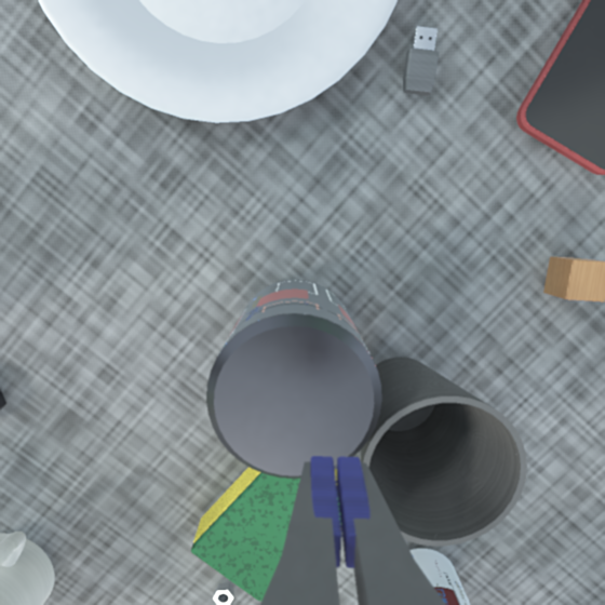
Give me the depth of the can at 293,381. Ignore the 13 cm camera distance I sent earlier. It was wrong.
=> 17.4 cm
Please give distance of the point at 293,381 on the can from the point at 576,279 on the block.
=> 19.1 cm
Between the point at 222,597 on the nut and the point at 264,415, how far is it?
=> 23 cm
